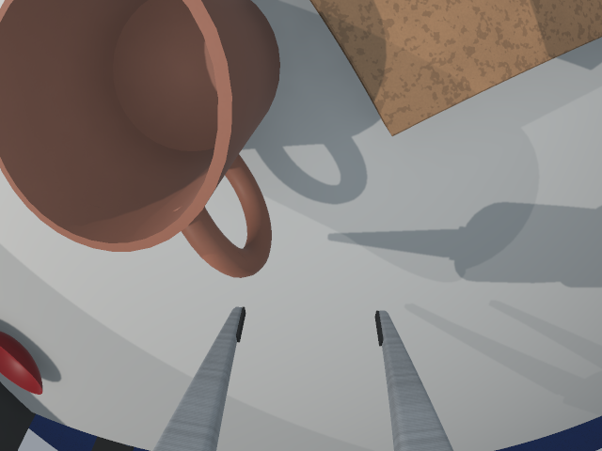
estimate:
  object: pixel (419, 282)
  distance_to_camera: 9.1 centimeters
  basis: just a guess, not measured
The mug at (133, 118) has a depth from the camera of 14.1 centimeters.
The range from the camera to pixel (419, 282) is 18.8 centimeters.
